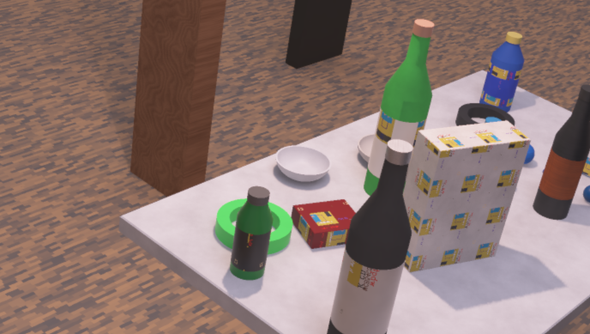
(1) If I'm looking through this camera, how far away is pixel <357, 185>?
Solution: Around 164 cm.
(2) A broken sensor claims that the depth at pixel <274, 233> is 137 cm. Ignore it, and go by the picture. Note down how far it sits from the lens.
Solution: I'd say 144 cm.
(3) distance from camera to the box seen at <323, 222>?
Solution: It's roughly 147 cm from the lens.
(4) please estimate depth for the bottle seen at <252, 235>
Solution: 133 cm from the camera.
